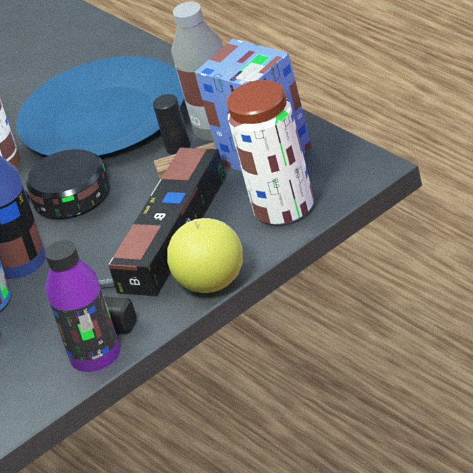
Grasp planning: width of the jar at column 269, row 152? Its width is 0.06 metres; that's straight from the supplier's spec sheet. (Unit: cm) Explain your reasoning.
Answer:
True size = 6.0 cm (from the question)
So the width is 6.0 cm.
